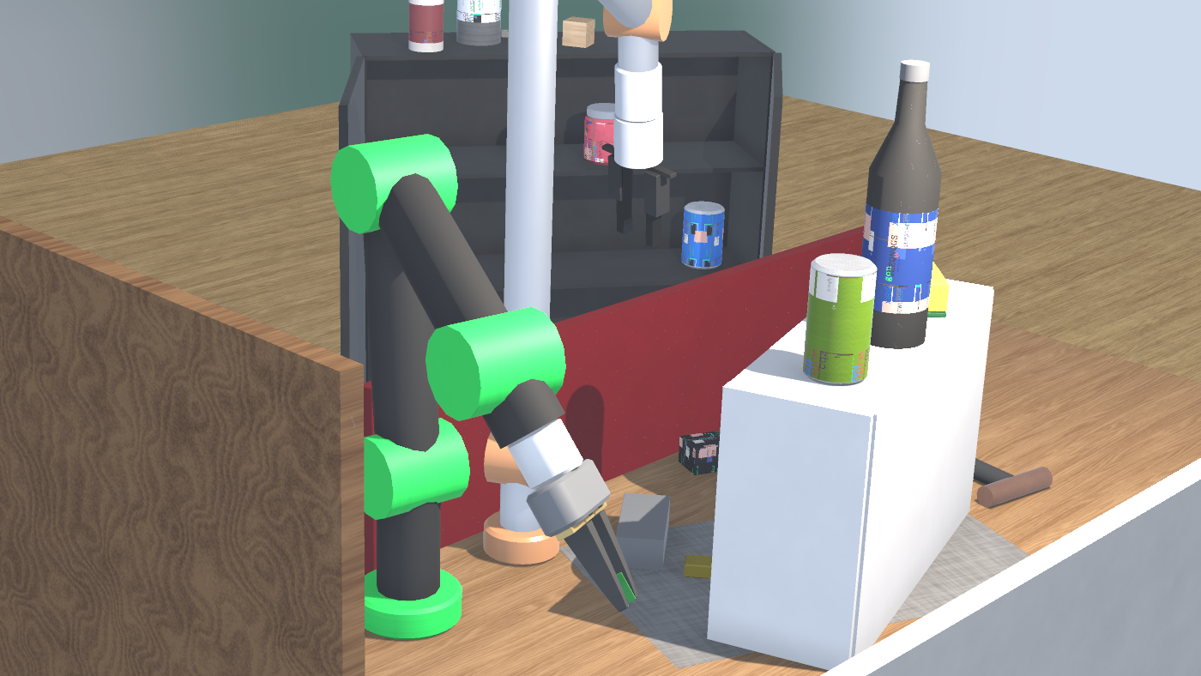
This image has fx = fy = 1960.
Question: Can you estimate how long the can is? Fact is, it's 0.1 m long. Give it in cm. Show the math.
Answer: True size: about 10.0 cm (as stated)
There's nothing to calculate: the length is 10.0 cm.
